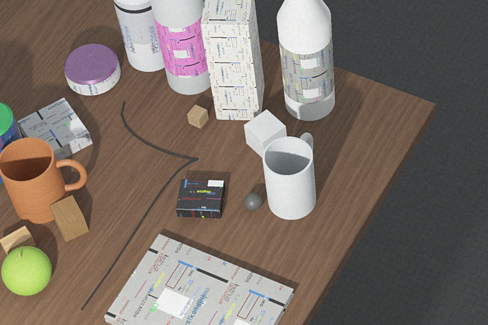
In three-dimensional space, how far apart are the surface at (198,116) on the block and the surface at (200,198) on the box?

15 centimetres.

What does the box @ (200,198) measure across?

7 centimetres.

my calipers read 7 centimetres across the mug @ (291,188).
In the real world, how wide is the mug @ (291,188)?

7 centimetres.

